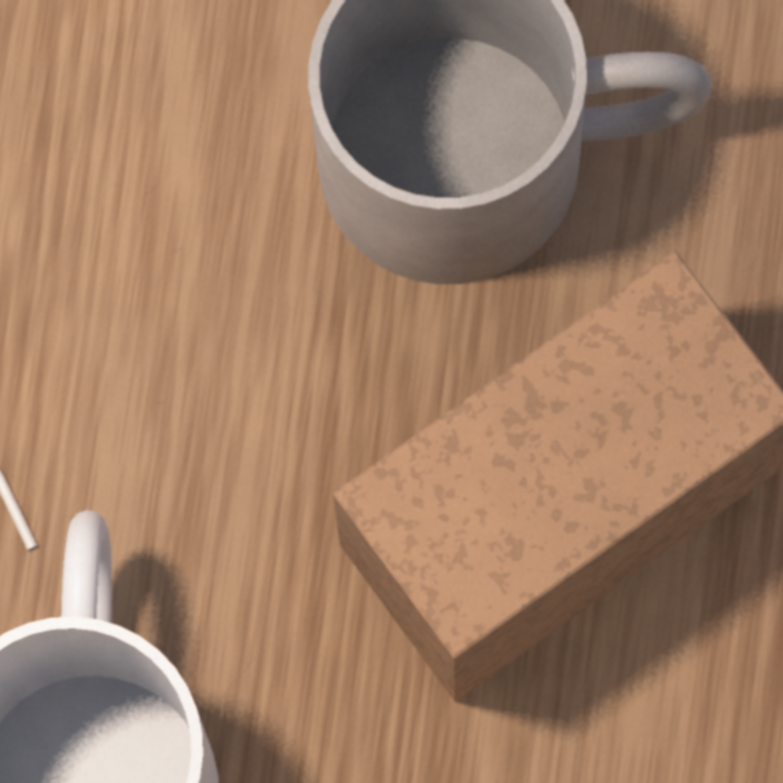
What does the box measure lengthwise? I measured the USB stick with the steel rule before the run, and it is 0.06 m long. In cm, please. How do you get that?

Distance from the camera ≈ 135.9 cm
Edges: (384, 604), (747, 345)
Size in pixels = √((747 − 384)² + (604 − 345)²) = 446 px
Focal length ≈ 4860 px
Real size = distance from the camera × size in pixels / focal length = 135.9 × 446 / 4860 = 12.5 cm
